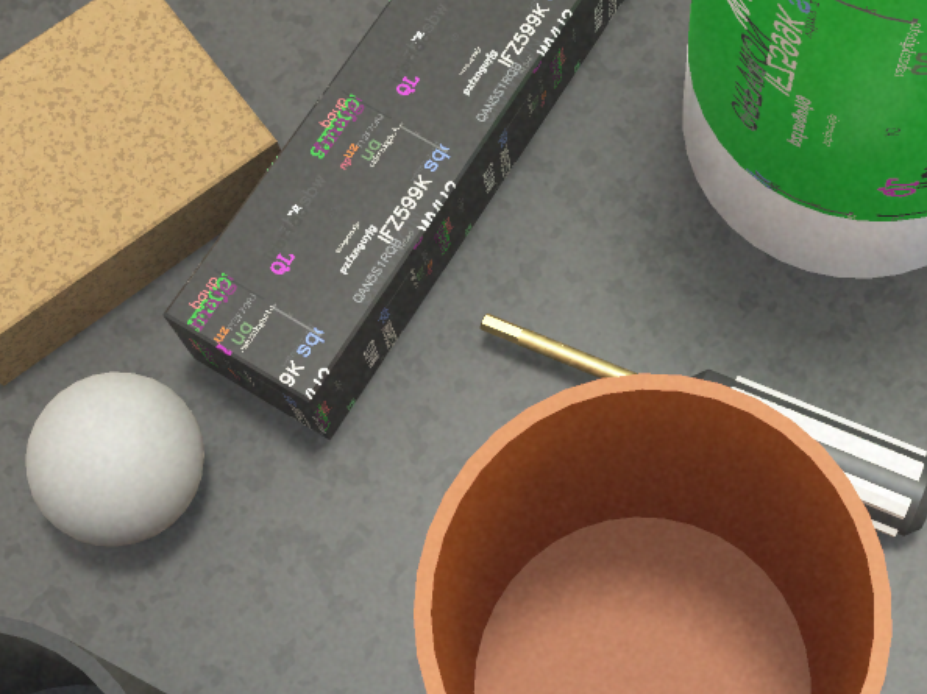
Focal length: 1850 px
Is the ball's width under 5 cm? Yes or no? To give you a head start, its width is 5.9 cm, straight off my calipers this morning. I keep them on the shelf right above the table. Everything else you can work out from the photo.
No
